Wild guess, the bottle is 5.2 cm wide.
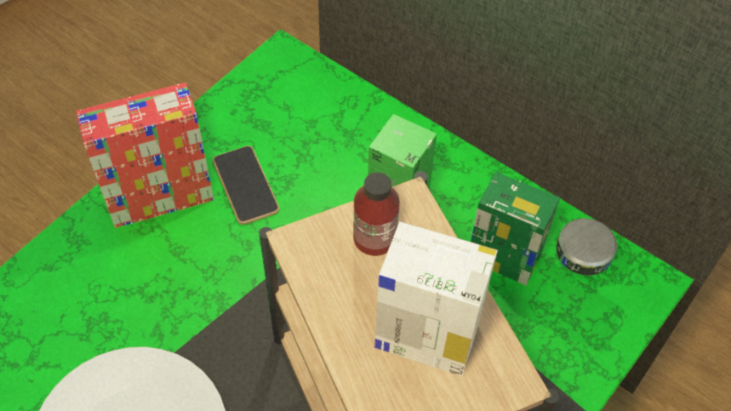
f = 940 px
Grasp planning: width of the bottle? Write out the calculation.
Distance ≈ 104.2 cm
Endpoints: (353, 212), (398, 215)
Apparent size = √((398 - 353)² + (215 - 212)²) = 45 px
True size = distance · apparent size / focal length = 104.2 · 45 / 940 = 5.0 cm
